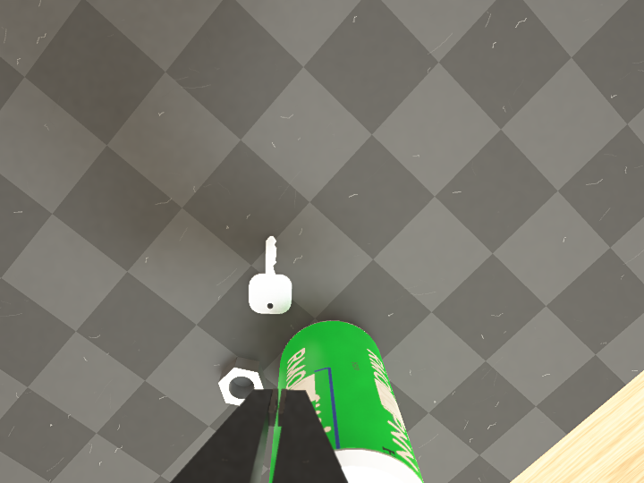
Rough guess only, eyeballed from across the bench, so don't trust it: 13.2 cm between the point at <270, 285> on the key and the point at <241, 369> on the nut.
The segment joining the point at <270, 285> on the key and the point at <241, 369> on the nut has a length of 5.6 cm.
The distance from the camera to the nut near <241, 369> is 27.1 cm.
